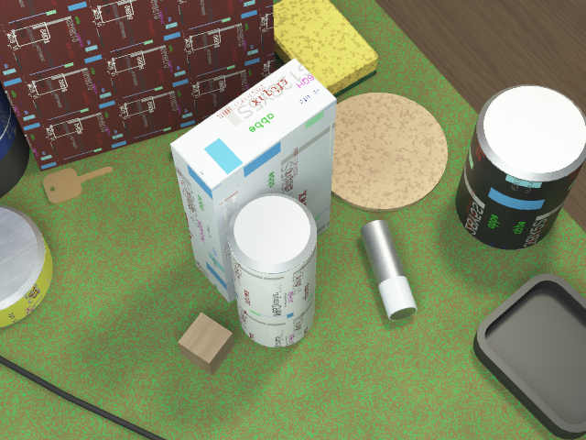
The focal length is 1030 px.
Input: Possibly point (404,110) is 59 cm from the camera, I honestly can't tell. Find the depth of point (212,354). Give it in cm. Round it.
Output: 68 cm
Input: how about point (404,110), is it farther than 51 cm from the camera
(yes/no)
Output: yes
